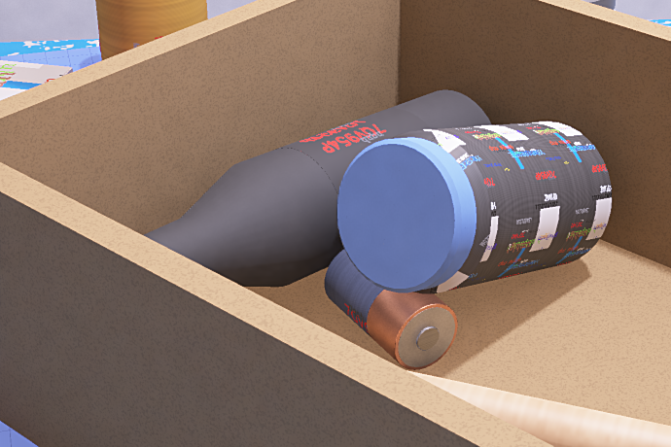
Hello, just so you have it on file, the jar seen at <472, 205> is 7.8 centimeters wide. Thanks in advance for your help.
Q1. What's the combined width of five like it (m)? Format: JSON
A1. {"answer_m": 0.39}

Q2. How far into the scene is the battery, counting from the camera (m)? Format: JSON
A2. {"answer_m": 0.728}

